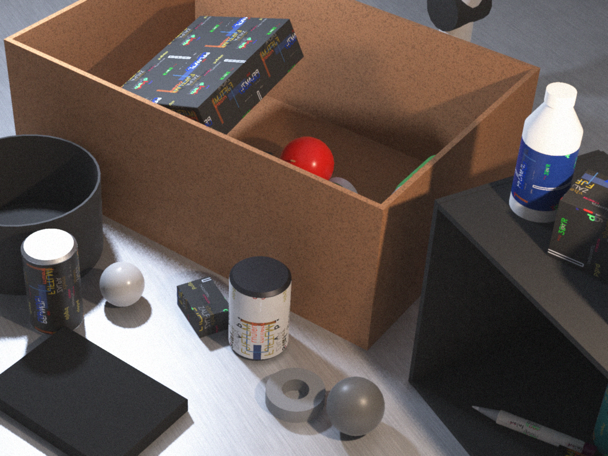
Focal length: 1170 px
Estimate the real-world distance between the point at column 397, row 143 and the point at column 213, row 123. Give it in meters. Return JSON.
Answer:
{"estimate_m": 0.38}
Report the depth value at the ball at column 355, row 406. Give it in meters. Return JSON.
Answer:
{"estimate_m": 1.29}
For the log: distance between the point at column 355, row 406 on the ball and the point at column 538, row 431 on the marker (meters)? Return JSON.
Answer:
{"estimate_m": 0.21}
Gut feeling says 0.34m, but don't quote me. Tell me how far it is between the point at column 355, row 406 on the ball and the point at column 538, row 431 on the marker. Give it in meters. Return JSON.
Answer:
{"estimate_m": 0.21}
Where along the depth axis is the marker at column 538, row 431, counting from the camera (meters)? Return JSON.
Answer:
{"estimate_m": 1.33}
